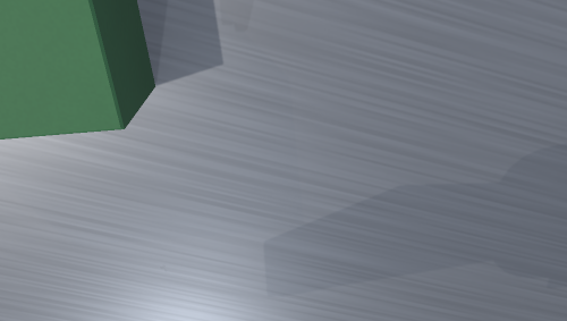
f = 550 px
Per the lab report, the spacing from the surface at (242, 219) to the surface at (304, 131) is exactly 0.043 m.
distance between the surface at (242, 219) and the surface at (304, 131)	0.043 m
